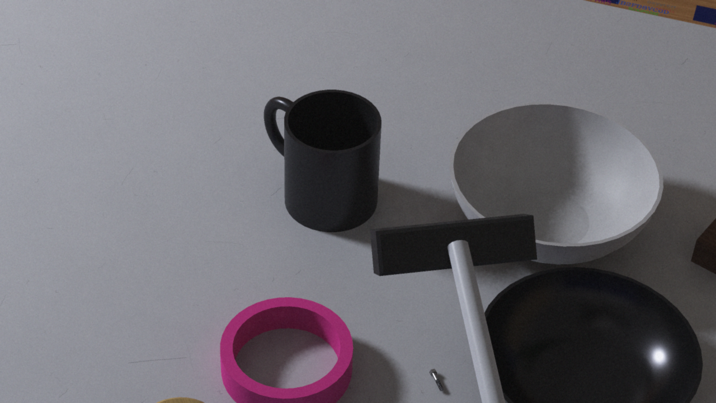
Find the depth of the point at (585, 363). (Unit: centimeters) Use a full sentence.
The point at (585, 363) is at a depth of 106.1 centimeters.
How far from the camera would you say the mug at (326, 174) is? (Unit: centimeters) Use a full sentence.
The range from the camera to the mug at (326, 174) is 111.4 centimeters.
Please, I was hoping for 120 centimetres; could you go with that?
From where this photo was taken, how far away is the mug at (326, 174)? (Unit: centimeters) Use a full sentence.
Along the camera's viewing axis, the mug at (326, 174) is 111.4 centimeters out.
